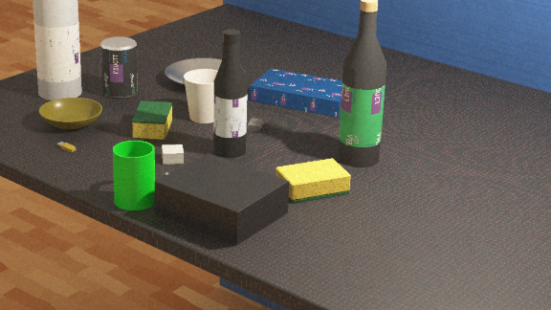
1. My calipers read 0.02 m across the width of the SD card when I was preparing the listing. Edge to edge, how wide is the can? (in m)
Looks like 0.07 m.
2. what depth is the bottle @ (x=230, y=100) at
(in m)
About 2.01 m.
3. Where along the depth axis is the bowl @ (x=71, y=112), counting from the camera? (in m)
Approximately 2.21 m.
